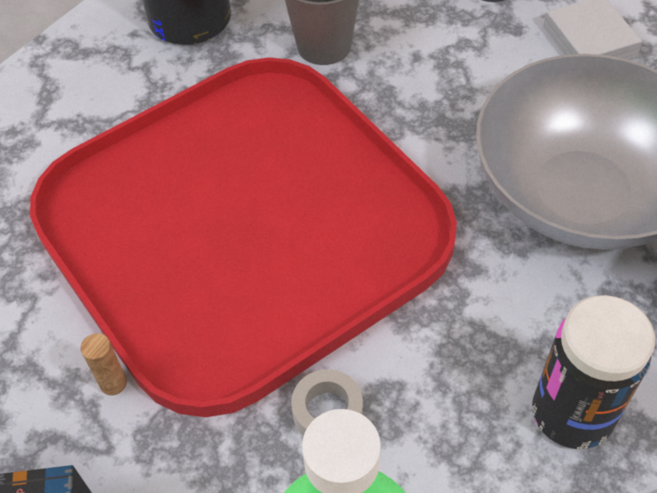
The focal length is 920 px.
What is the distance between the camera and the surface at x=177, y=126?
850 millimetres

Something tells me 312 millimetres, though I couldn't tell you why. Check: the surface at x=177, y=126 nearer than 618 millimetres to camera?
nope

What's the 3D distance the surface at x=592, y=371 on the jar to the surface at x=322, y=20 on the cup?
424 millimetres

